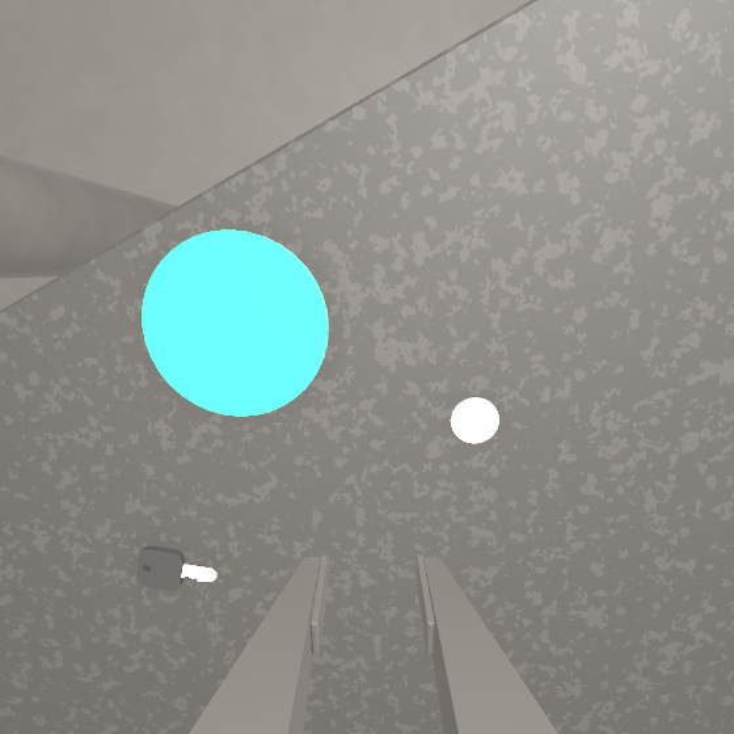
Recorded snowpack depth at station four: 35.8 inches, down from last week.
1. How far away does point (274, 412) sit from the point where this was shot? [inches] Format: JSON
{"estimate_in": 8.6}
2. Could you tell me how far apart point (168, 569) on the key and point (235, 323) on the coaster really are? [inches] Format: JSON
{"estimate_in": 5.5}
